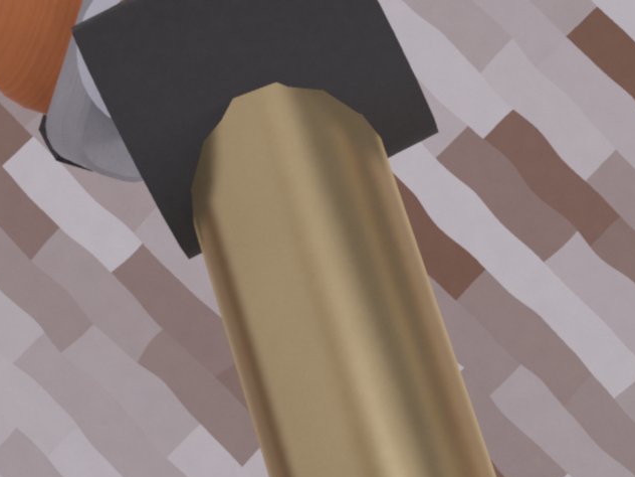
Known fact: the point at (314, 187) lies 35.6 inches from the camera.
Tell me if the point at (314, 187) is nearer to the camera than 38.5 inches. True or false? True
